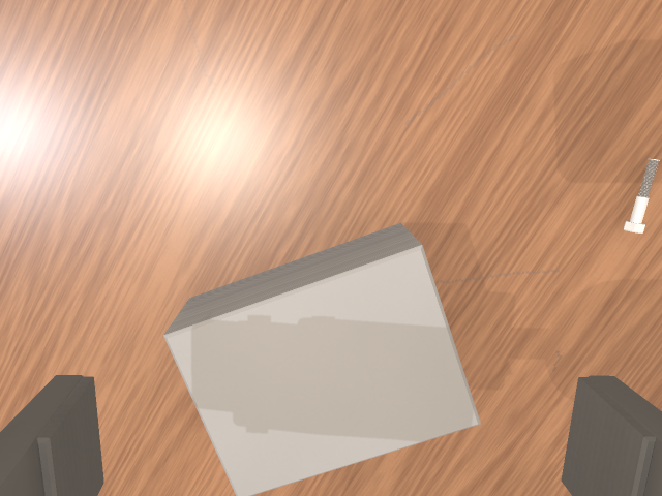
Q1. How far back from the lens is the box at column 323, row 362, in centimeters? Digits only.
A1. 12.6

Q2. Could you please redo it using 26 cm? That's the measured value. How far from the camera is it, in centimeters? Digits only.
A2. 26

